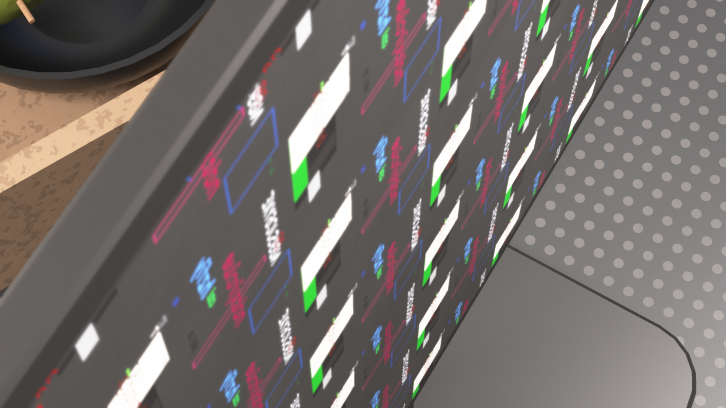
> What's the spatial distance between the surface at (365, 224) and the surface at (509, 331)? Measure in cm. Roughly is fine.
32cm.
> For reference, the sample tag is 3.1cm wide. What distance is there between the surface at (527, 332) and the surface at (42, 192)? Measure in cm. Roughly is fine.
19cm.
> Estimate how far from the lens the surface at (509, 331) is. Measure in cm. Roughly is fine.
64cm.
